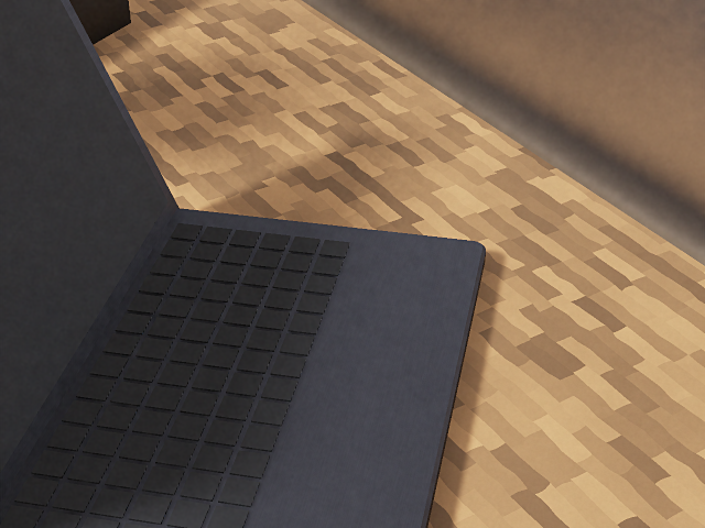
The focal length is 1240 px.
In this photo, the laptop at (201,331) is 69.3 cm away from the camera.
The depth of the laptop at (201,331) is 69.3 cm.
